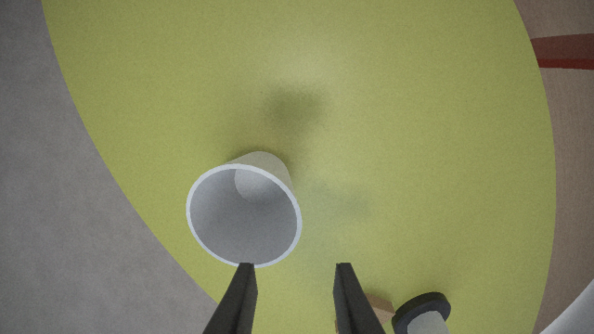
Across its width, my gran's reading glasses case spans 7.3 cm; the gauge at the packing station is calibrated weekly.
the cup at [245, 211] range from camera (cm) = 21.7
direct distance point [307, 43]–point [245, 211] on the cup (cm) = 15.8
